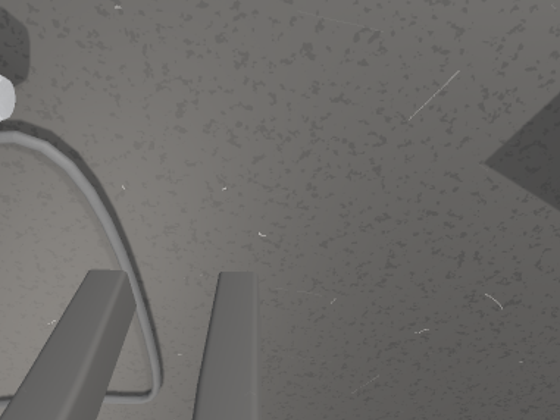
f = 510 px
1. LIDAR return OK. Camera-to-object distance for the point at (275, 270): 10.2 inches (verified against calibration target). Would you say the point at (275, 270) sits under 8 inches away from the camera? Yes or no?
No.
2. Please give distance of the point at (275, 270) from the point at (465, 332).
I get 4.7 inches.
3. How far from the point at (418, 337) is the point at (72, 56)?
It comes to 8.9 inches.
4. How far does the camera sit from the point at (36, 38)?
The depth is 7.2 inches.
